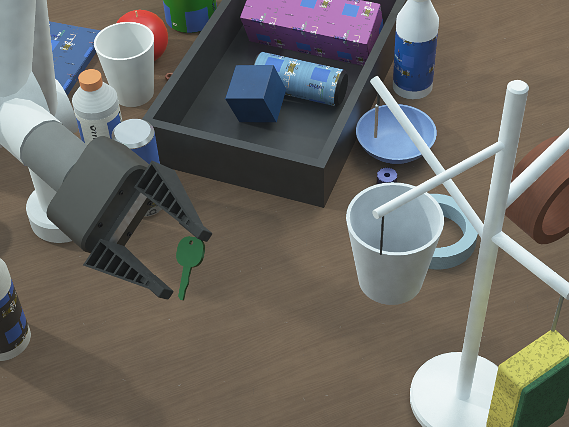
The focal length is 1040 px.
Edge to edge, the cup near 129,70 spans 72 millimetres.
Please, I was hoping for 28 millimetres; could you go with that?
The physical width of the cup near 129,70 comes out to 72 millimetres.
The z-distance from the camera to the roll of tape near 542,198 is 991 millimetres.
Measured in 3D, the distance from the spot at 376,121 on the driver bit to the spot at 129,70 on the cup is 536 millimetres.
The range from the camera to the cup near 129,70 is 1452 millimetres.
